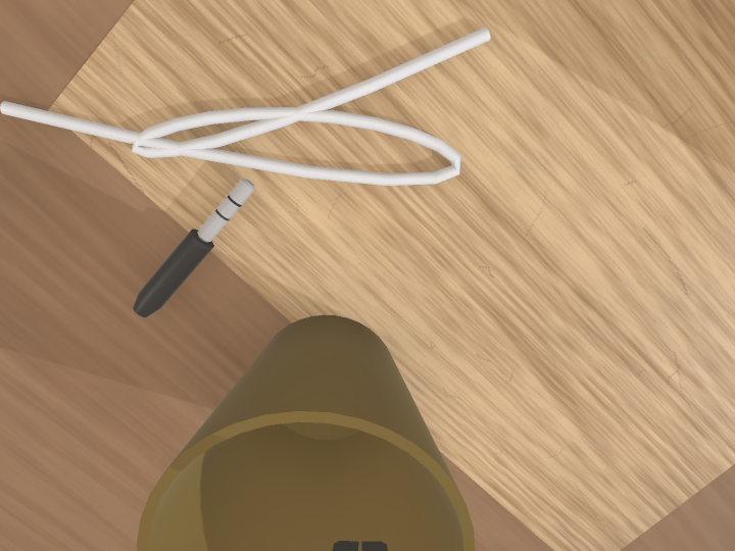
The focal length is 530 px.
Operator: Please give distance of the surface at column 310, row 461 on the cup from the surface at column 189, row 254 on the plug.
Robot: It comes to 10.1 cm.
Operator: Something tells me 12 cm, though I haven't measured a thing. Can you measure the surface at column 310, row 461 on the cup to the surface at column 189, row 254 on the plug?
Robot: Approximately 10.1 cm.
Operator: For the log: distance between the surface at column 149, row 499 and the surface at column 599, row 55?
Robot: roughly 21.2 cm
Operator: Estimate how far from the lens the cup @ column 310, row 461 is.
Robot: I'd say 22.7 cm.
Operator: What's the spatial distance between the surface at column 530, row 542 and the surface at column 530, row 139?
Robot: They're about 19.7 cm apart.
